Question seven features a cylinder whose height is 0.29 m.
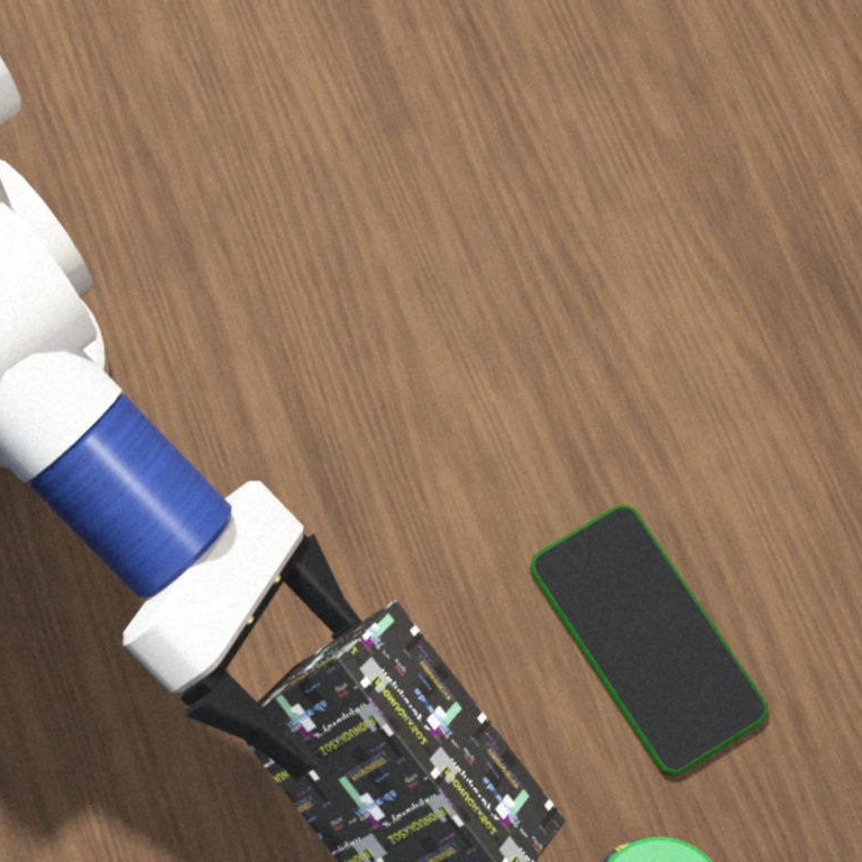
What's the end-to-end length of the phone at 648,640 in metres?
0.14 m

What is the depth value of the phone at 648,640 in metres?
1.27 m

